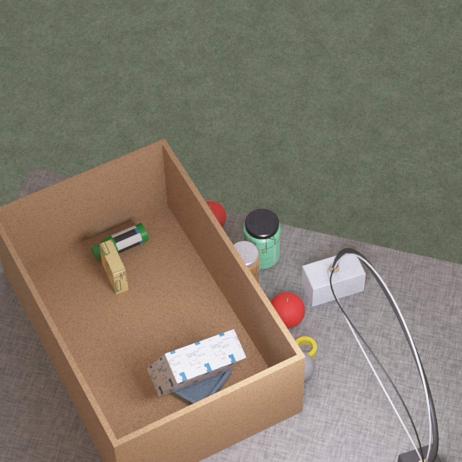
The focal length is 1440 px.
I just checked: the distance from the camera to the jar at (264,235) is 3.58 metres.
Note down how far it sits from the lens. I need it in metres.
3.58
